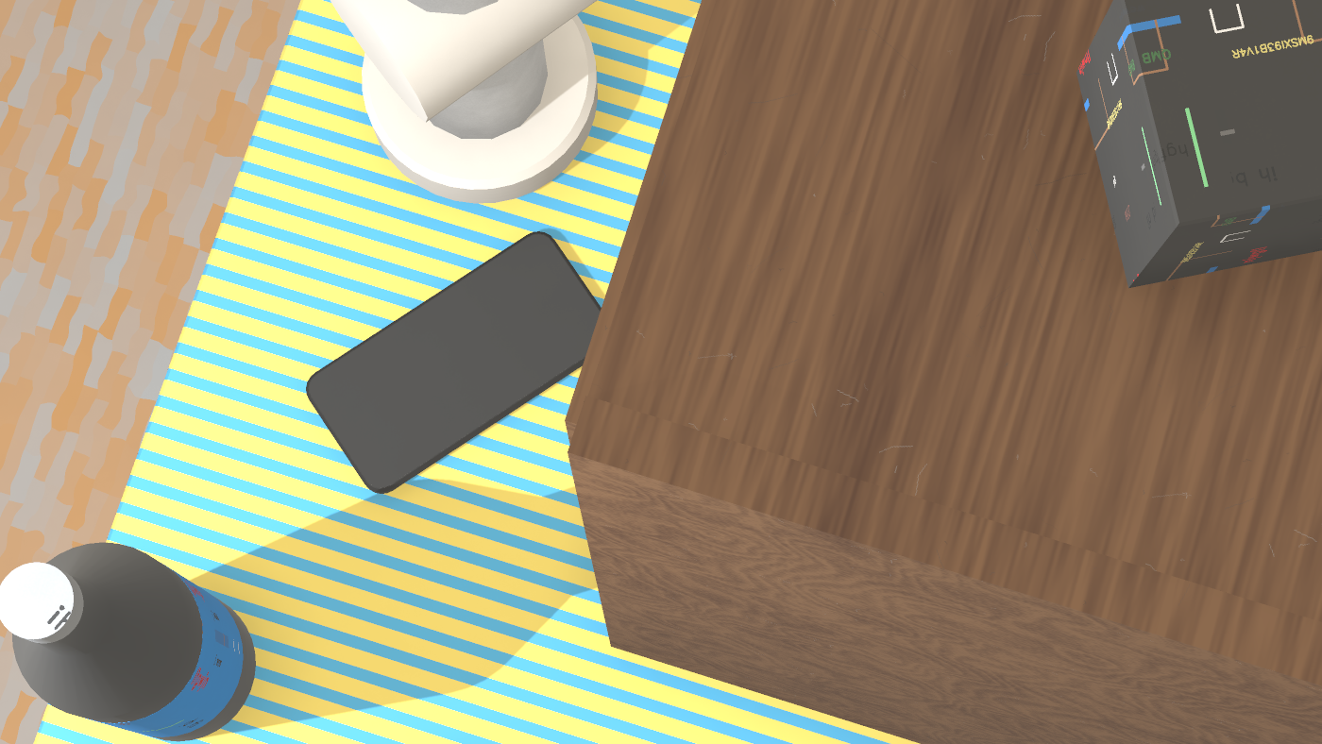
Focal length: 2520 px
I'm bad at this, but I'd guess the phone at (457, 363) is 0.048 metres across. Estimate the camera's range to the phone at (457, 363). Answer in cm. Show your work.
Real size ≈ 7.4 cm
Edge pixels: (421, 303), (499, 420)
Size in pixels = √((499 − 421)² + (420 − 303)²) = 141 px
Depth = focal length × real size / size in pixels = 2520 × 7.4 / 141 = 132.3 cm
